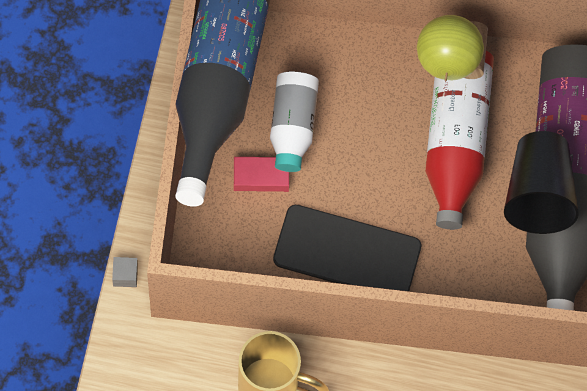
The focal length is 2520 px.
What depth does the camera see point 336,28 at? 9.7 feet
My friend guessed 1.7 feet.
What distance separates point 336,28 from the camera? 9.7 feet
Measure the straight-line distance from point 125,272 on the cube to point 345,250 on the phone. 0.8 feet
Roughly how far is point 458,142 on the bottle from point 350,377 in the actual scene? 1 foot
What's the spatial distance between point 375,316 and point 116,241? 1.1 feet
